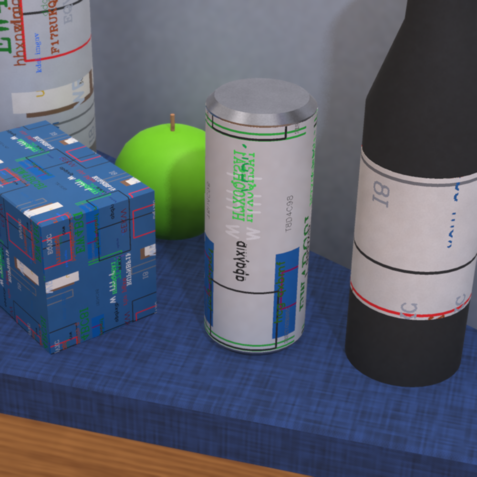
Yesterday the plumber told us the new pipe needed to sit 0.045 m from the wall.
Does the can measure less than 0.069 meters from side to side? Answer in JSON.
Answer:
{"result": true}
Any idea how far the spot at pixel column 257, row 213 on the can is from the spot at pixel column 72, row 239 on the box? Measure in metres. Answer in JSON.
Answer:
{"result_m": 0.093}
